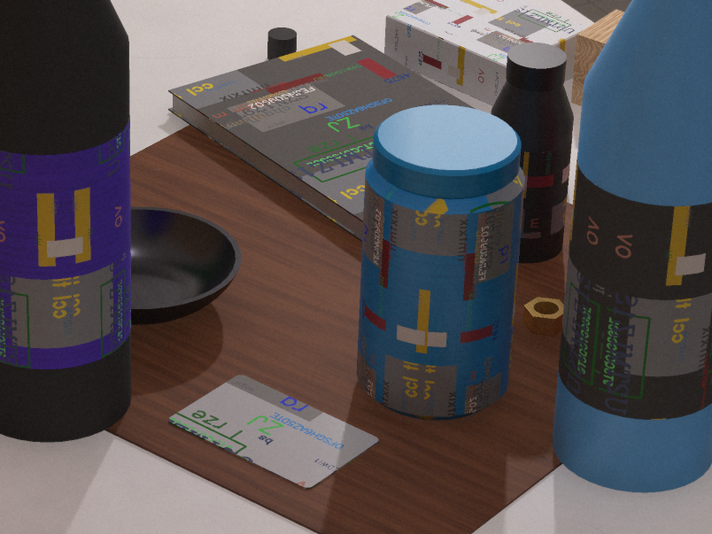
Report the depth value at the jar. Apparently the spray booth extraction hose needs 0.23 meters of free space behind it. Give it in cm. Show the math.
Actual size ≈ 14.8 cm
Endpoints: (426, 419), (450, 105)
Size in the image = √((450 - 426)² + (419 - 105)²) = 315 px
Focal length ≈ 2790 px
Depth = focal length × actual size / size in the image = 2790 × 14.8 / 315 = 131.1 cm
